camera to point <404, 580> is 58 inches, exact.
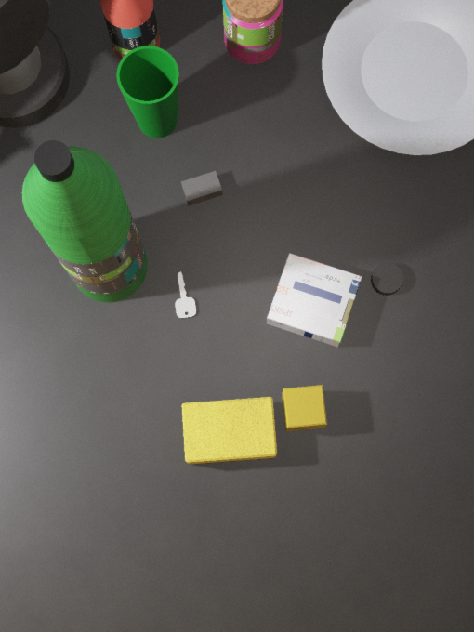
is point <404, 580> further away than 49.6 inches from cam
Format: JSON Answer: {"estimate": true}
